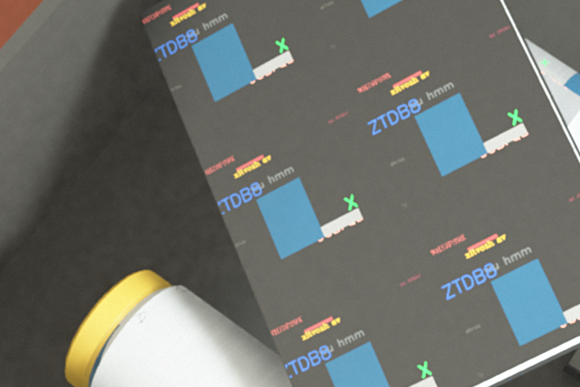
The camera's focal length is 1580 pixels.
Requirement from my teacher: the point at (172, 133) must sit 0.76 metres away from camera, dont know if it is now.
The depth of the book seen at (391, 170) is 0.7 metres.
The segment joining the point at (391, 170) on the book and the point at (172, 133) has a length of 0.21 metres.
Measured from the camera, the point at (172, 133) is 0.88 metres away.
